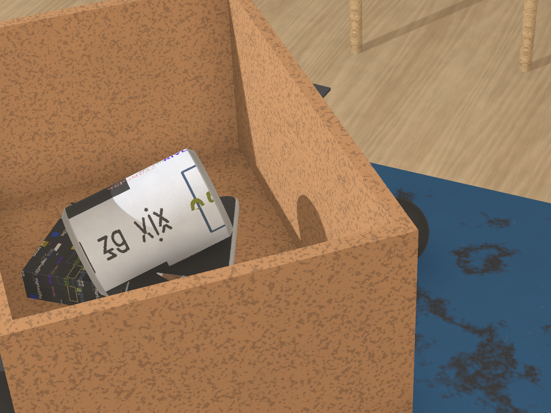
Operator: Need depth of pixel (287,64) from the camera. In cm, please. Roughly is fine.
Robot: approximately 92 cm
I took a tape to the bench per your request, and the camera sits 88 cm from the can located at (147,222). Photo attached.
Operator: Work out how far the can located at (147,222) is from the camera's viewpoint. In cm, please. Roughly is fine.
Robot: 88 cm
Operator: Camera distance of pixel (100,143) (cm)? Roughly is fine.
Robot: approximately 108 cm
